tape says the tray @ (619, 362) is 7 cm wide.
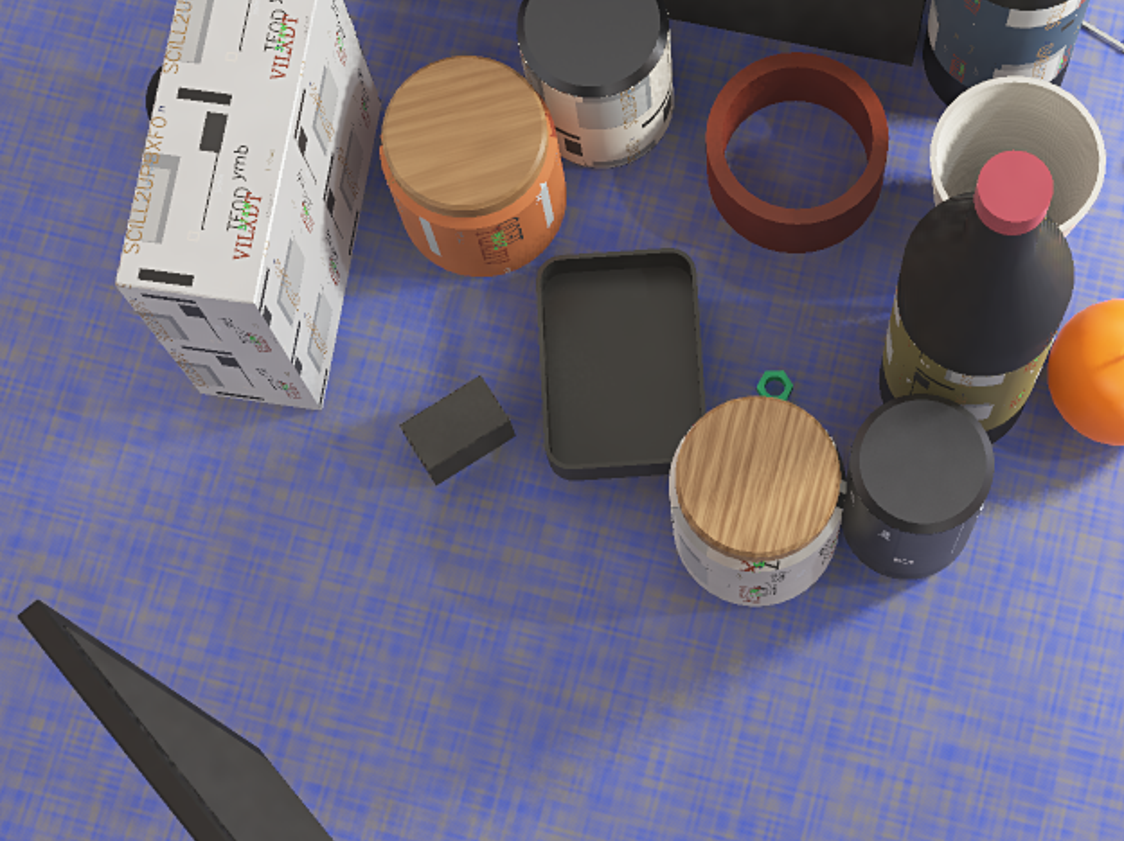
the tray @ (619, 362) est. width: 7 cm.
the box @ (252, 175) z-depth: 97.4 cm.
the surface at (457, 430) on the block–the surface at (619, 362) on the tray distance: 8.1 cm.
